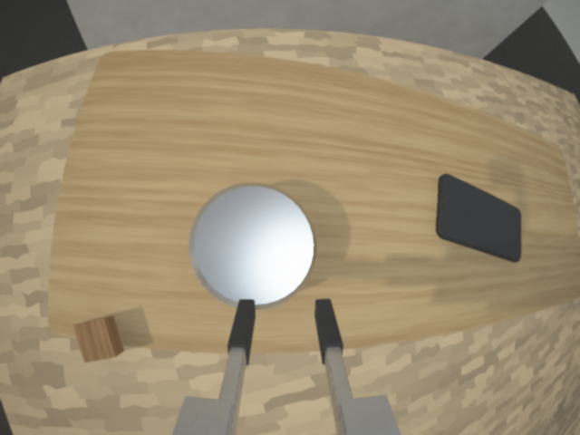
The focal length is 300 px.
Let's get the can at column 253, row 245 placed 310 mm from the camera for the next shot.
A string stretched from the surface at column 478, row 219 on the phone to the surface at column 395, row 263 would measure 113 mm.
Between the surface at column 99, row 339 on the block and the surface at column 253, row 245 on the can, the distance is 128 mm.
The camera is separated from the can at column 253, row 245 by 189 mm.
